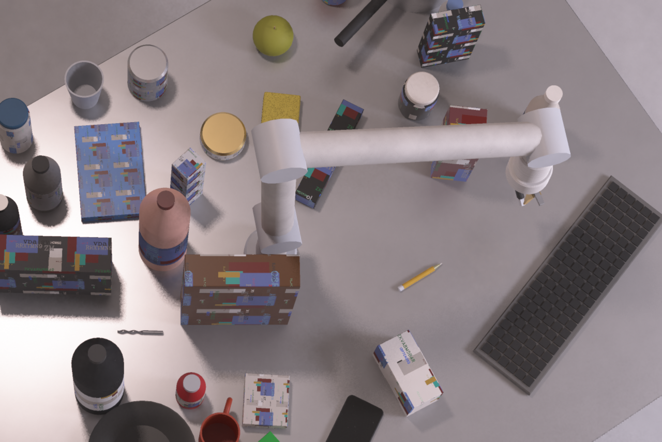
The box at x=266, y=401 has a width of 0.08 m.
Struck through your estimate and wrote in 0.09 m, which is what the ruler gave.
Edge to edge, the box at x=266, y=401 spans 0.09 m.
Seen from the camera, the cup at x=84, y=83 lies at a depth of 4.25 m.
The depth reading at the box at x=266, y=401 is 4.08 m.
